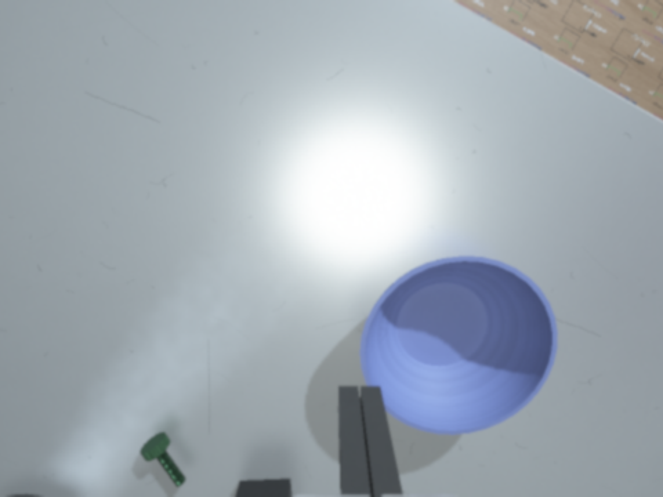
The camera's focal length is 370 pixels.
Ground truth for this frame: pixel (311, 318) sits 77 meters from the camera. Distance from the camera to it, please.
Roughly 0.253 meters. The 77 meters figure must have the wrong number or unit.
